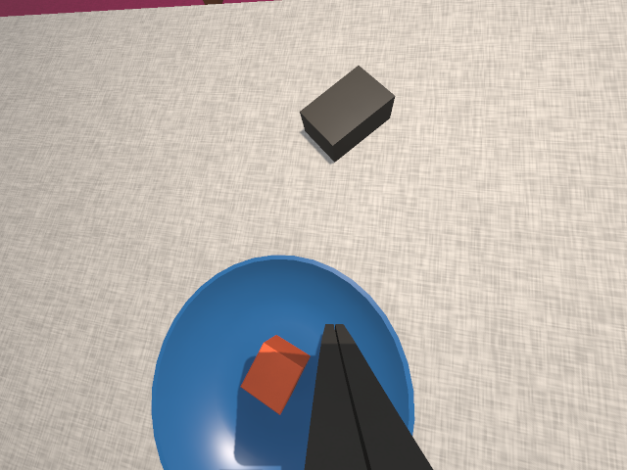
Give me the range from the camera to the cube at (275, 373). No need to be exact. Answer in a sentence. The camera is 6 inches from the cube at (275, 373).
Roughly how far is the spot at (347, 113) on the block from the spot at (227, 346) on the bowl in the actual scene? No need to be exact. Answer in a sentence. They're about 8 inches apart.
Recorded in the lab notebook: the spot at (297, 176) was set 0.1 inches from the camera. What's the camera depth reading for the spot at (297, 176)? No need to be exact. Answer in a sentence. 0.1 inches can't be right. It looks like about 8 inches.
